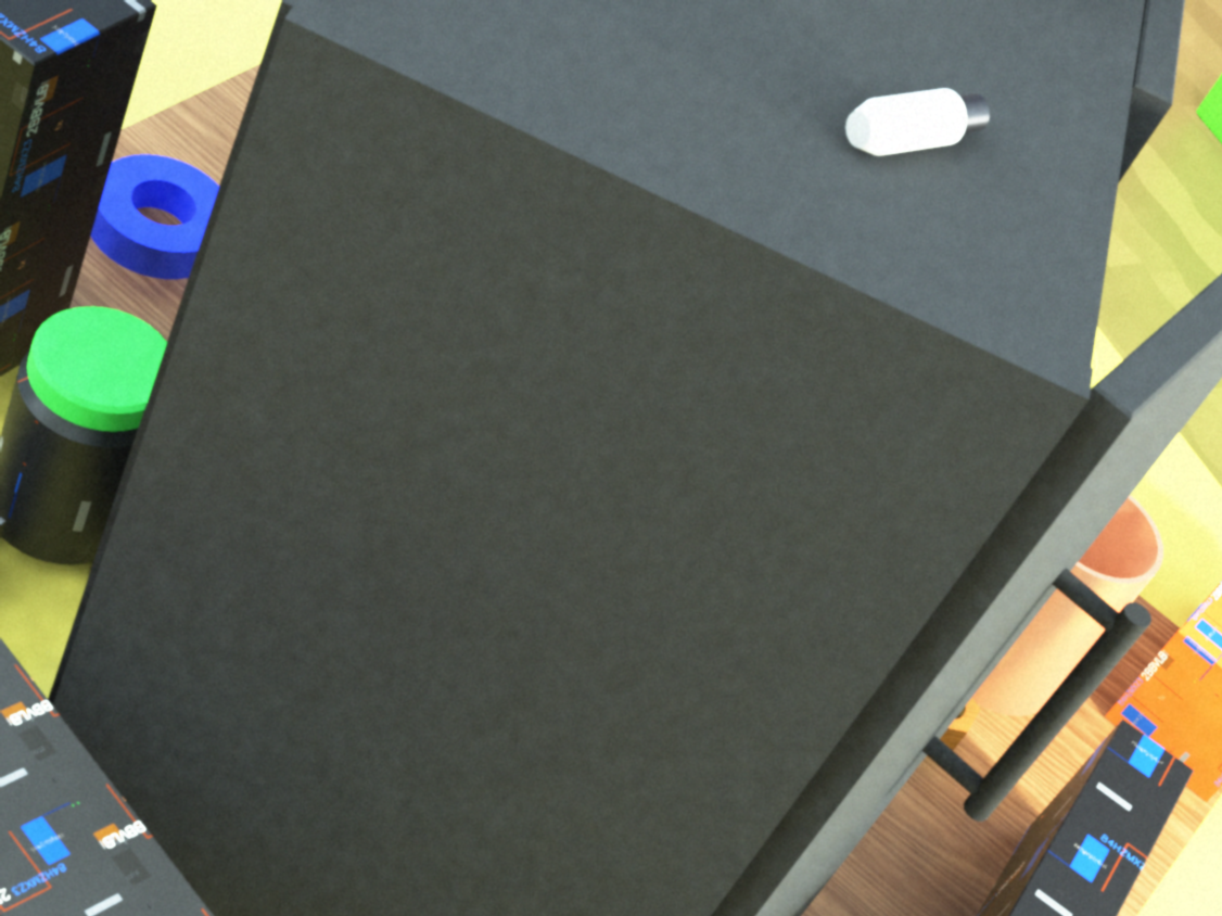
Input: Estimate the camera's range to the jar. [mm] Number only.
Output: 965
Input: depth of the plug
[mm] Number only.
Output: 682
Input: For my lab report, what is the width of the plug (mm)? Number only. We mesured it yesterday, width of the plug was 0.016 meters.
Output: 16
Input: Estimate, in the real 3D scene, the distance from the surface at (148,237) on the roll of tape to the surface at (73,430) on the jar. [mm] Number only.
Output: 212
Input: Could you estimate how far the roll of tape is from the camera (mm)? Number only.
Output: 1167
